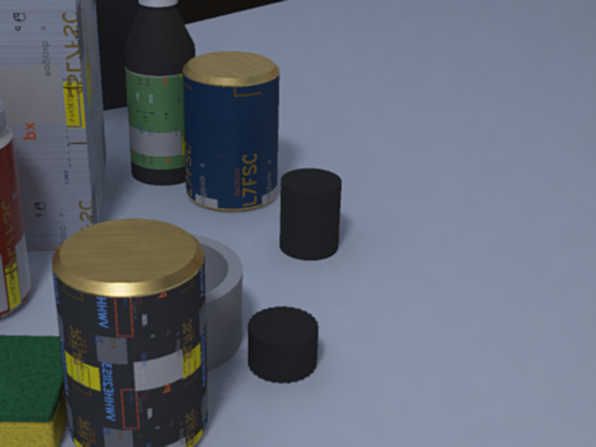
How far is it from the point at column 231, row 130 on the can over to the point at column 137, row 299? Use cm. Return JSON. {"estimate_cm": 29.4}
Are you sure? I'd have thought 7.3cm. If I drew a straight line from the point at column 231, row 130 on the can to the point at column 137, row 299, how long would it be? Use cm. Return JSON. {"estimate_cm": 29.4}
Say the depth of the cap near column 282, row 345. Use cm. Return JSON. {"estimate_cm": 54.4}
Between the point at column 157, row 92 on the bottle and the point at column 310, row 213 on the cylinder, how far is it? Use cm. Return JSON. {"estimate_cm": 17.4}
